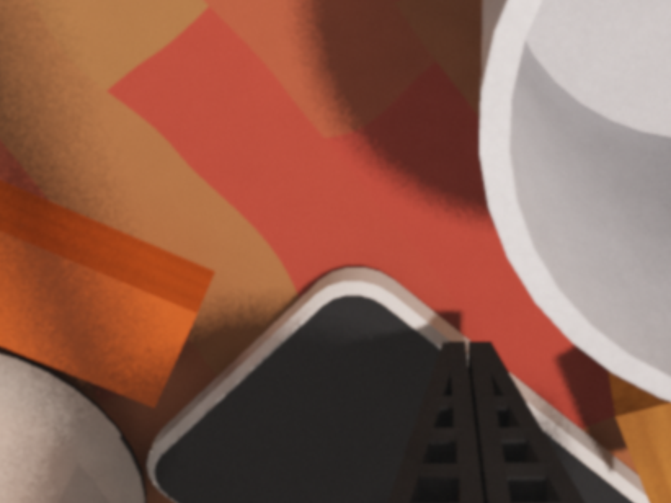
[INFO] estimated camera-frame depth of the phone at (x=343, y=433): 22 centimetres
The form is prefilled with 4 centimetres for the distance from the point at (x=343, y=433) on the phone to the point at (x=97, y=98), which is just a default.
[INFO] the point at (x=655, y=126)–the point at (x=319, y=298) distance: 7 centimetres
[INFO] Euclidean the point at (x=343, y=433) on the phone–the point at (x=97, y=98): 8 centimetres
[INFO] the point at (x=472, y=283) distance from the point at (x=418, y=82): 4 centimetres
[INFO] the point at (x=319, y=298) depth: 20 centimetres
